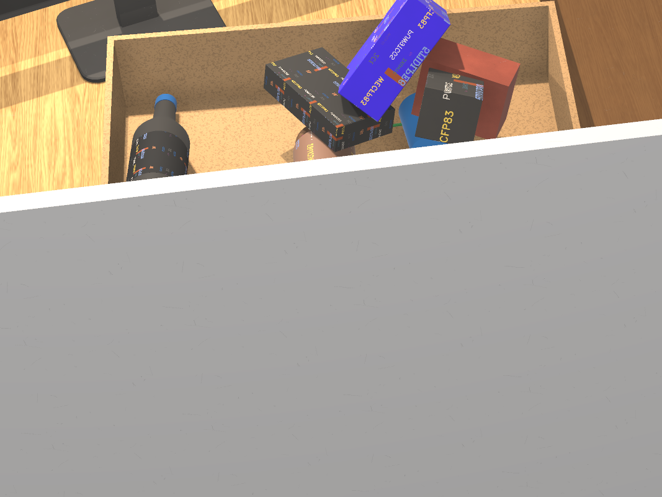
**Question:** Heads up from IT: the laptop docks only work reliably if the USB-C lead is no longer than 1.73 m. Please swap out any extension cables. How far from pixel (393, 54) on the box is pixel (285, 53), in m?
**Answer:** 0.25 m

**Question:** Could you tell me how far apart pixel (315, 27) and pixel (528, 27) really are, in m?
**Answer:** 0.29 m

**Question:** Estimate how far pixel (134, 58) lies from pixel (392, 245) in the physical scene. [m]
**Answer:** 0.92 m

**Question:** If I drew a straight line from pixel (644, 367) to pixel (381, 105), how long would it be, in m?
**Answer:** 0.61 m

